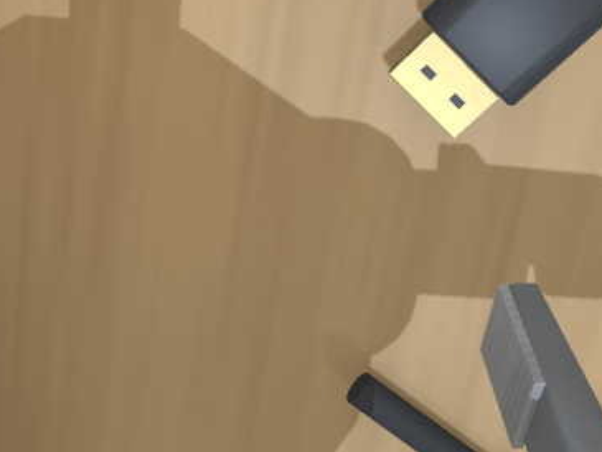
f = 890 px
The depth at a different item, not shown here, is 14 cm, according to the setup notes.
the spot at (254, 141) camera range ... 14.5 cm
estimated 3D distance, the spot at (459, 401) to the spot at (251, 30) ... 7.4 cm
